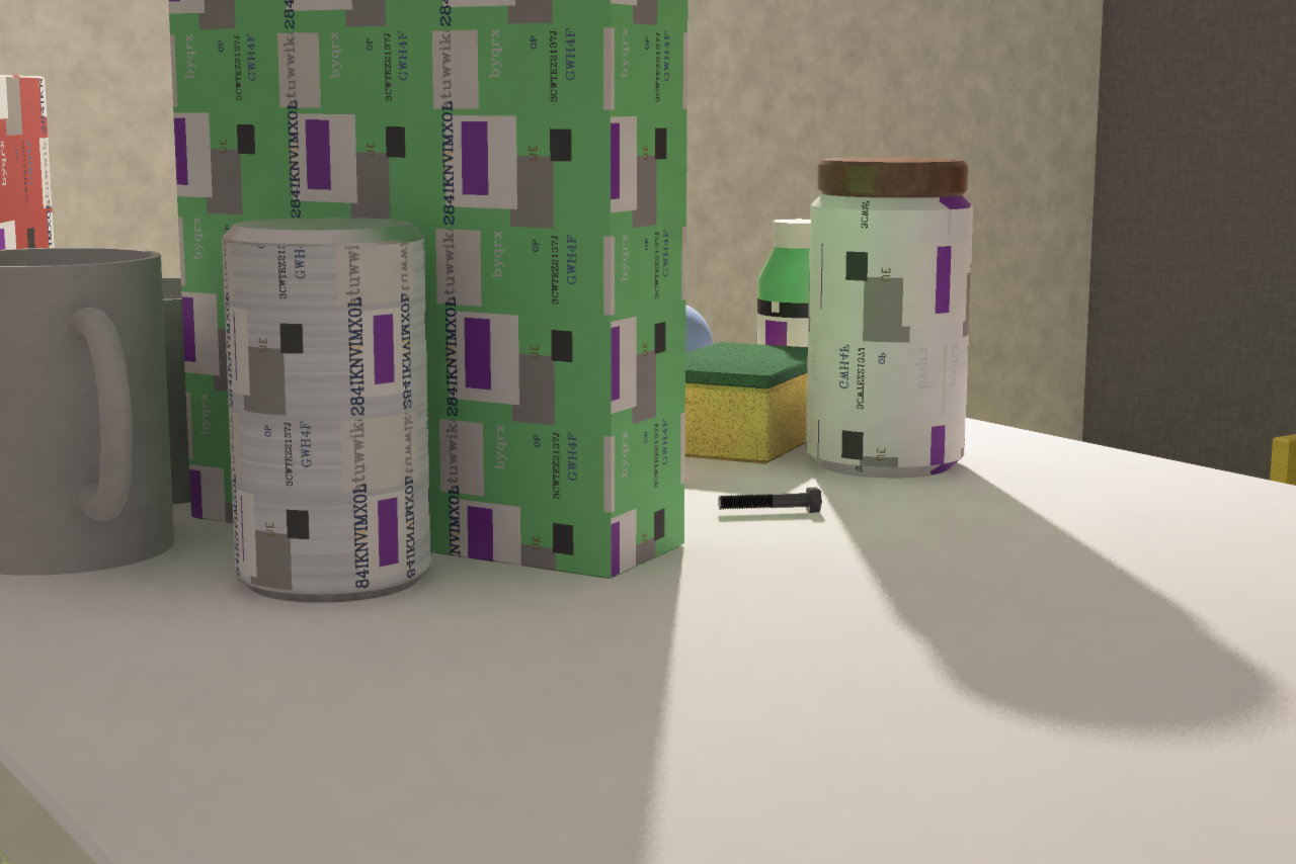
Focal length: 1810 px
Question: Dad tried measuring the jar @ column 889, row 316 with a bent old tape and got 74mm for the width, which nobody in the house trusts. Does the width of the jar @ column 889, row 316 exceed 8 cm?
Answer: no

